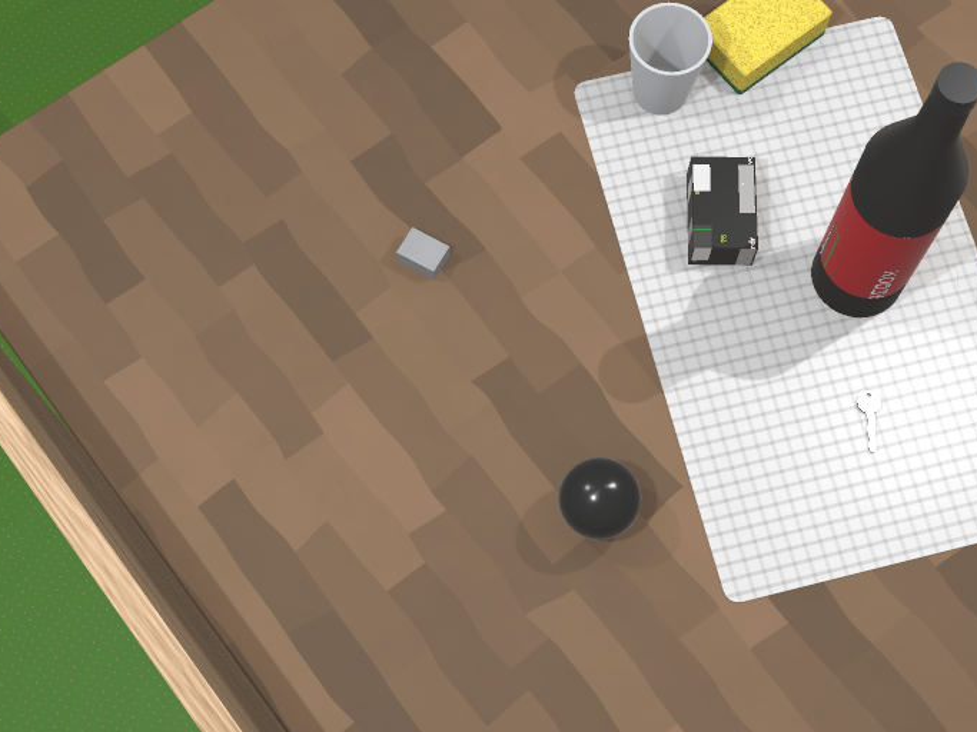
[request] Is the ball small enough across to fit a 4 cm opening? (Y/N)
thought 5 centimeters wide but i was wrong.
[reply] N
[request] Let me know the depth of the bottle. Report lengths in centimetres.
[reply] 110
